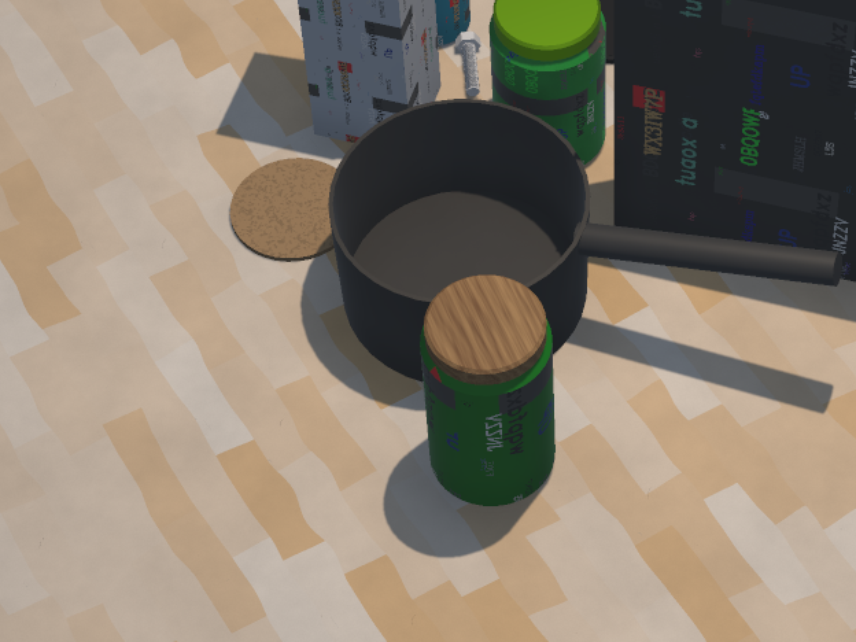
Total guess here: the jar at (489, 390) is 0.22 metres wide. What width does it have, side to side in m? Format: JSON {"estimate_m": 0.08}
